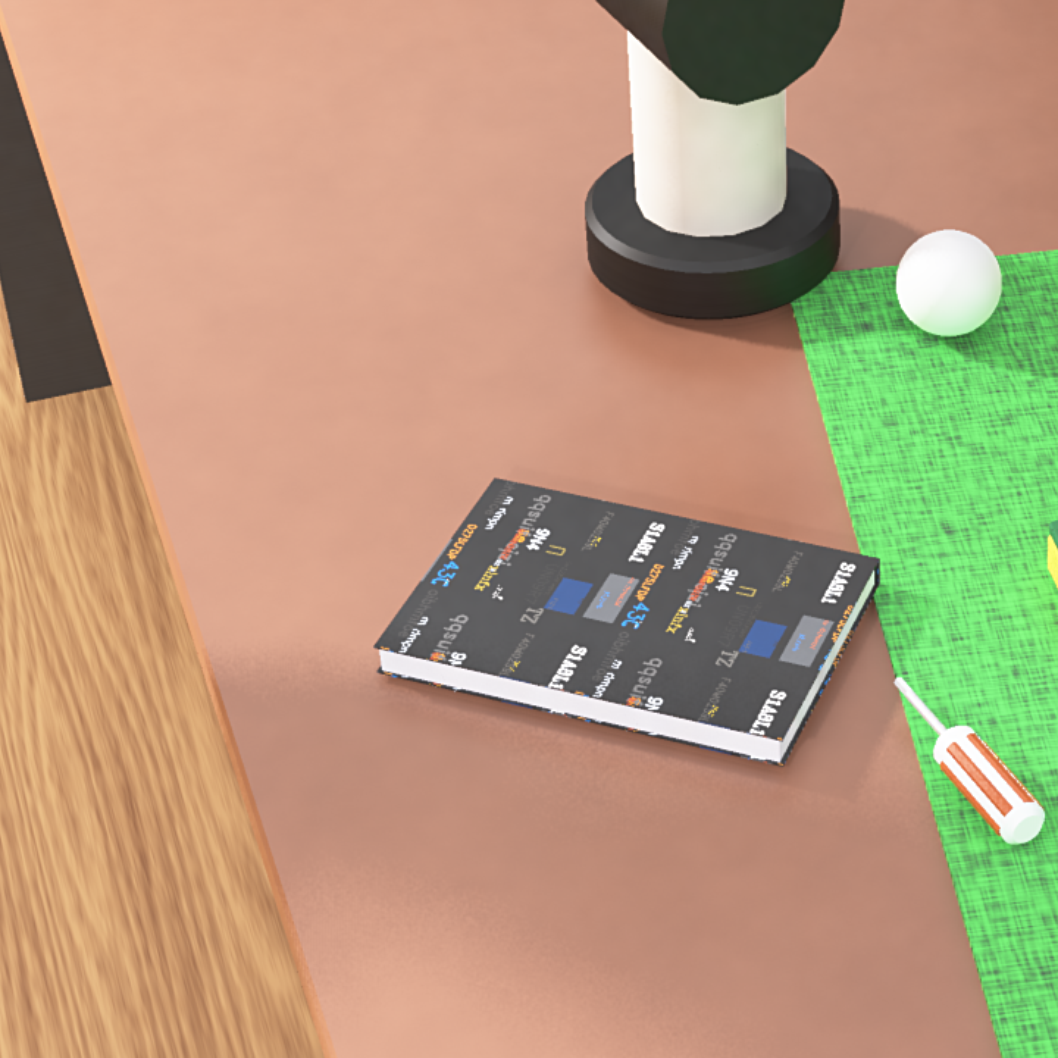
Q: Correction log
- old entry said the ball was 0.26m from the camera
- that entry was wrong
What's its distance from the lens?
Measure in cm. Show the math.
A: Actual size ≈ 5.2 cm
Opposite edges: (897, 283), (1001, 283)
Size in pixels = 1001 − 897 = 104 px
Focal length ≈ 3010 px
Depth = focal length × actual size ÷ size in pixels = 3010 × 5.2 ÷ 104 = 150.5 cm
